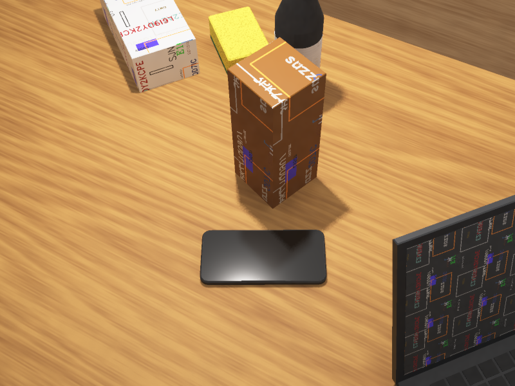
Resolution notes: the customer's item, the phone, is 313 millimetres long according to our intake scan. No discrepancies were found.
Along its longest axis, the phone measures 313 millimetres.
